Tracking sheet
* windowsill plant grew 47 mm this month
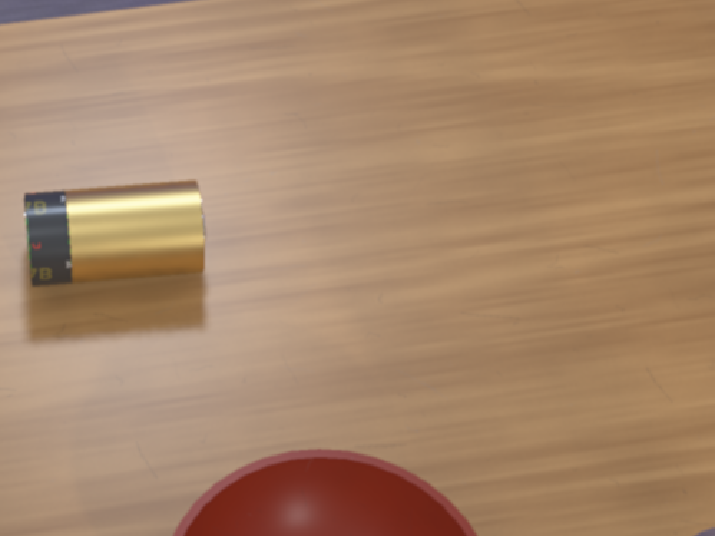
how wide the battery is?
About 32 mm.
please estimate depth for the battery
Depth: 734 mm.
